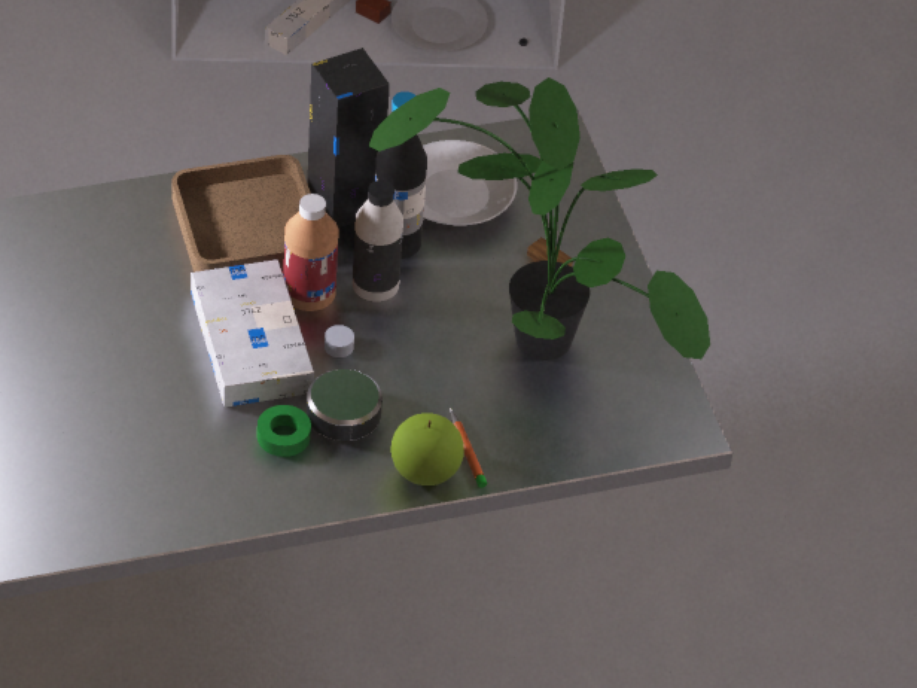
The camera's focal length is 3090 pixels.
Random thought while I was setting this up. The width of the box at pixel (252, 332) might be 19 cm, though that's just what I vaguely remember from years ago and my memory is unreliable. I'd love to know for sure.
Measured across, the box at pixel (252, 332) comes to 11 cm.
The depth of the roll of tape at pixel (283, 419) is 348 cm.
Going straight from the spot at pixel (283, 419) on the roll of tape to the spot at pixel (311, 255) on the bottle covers 20 cm.
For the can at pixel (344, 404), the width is 8 cm.
